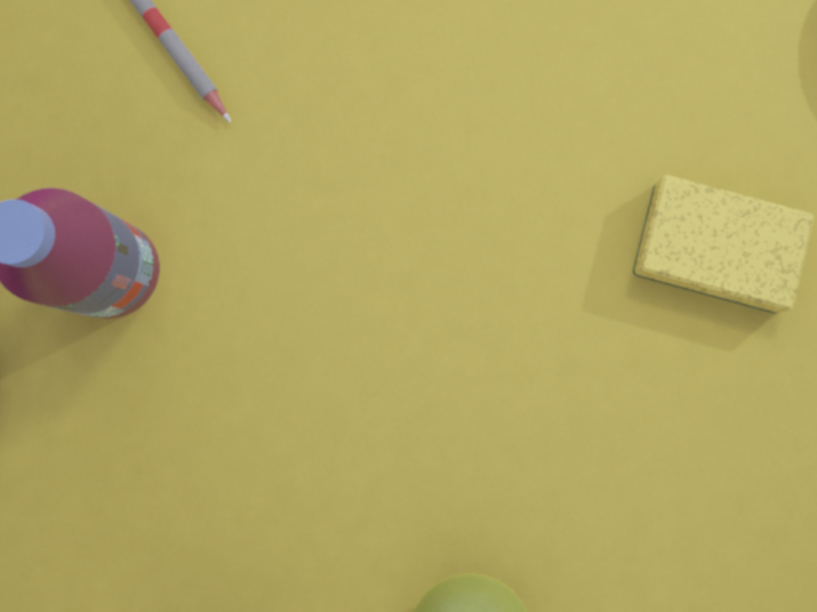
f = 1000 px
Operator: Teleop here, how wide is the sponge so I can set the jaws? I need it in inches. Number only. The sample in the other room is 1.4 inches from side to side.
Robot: 2.4
